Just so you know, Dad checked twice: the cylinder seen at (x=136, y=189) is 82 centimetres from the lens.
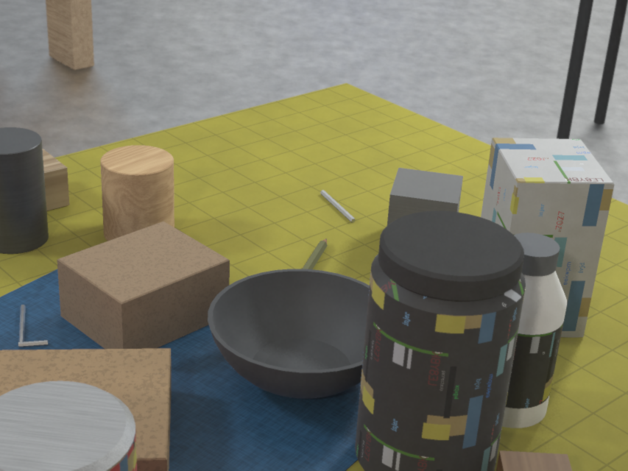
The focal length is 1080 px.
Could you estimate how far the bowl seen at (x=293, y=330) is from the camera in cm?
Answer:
74cm
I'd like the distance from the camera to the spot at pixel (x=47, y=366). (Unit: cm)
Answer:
64.6cm
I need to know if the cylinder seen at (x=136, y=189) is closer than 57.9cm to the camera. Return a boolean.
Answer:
False
